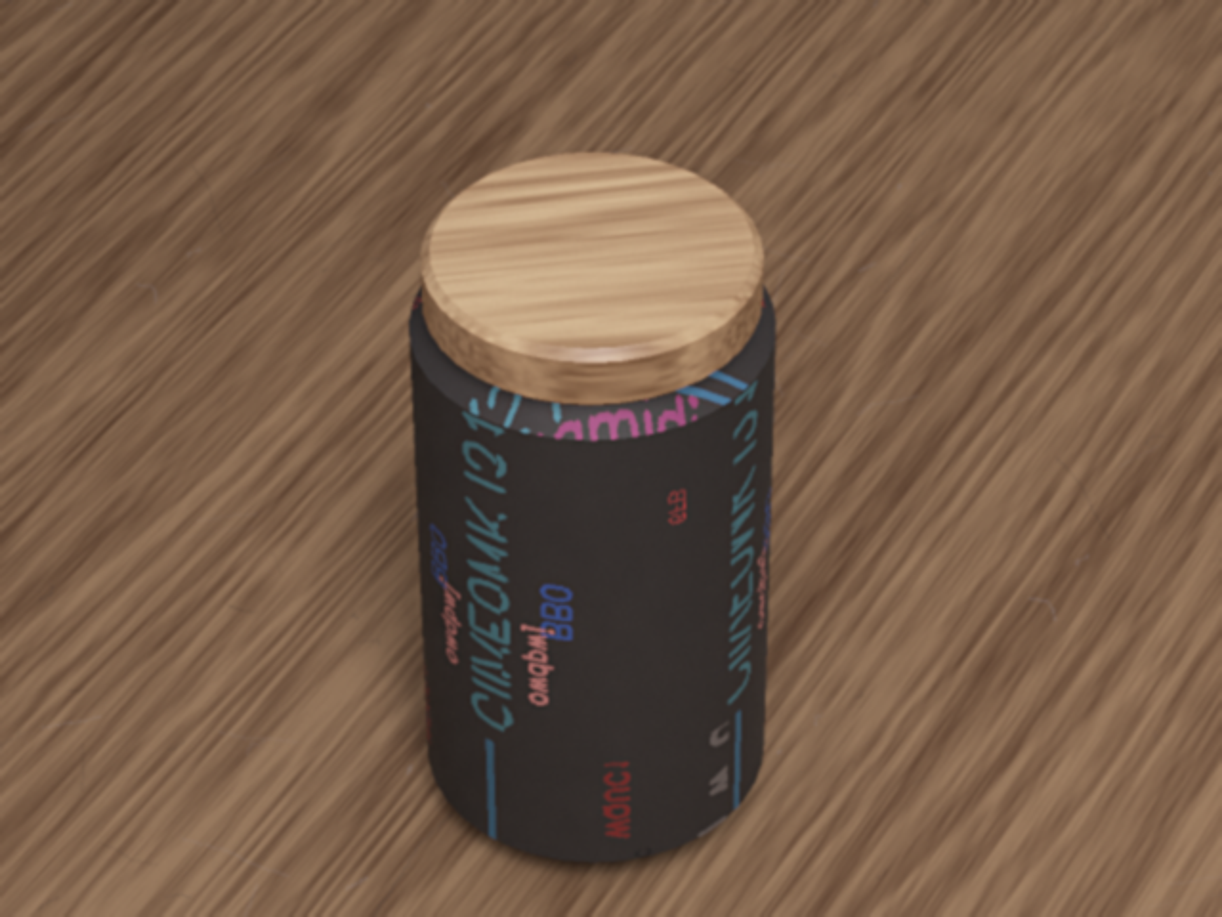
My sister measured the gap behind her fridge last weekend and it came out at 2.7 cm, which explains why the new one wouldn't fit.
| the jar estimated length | 16.1 cm |
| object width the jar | 7.7 cm |
